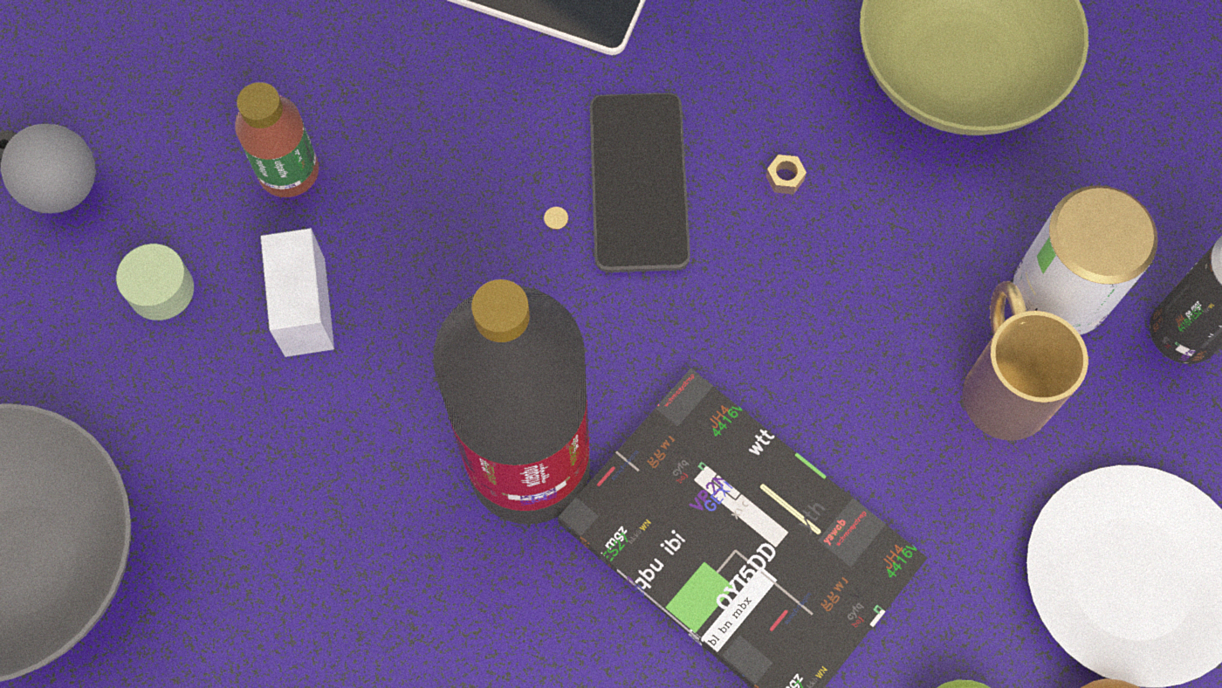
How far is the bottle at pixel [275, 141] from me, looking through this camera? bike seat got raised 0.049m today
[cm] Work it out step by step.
True size ~ 4.6 cm
Edges: (245, 152), (303, 127)
Apparent size = sqrt((303 - 245)**2 + (152 - 127)**2) = 63 px
Focal length ~ 1530 px
Depth = focal length * true size / apparent size = 1530 * 4.6 / 63 = 111.7 cm
